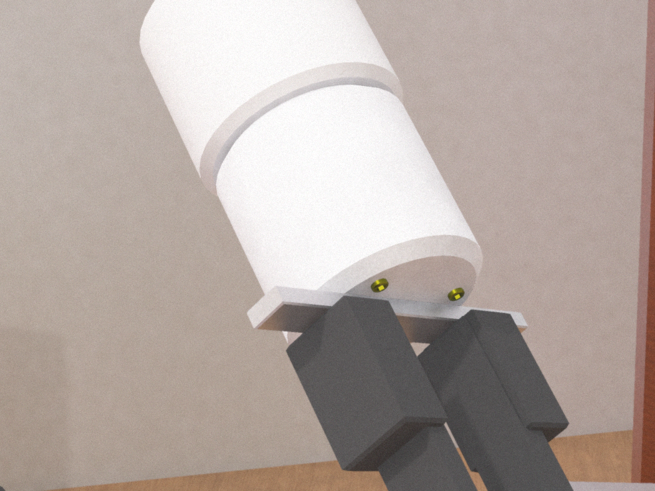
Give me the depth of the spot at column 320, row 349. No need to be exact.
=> Roughly 54 cm.
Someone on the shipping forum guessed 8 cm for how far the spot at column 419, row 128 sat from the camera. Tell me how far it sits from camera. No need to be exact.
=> Approximately 350 cm.
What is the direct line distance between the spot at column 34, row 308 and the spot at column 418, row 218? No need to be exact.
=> They're about 283 cm apart.
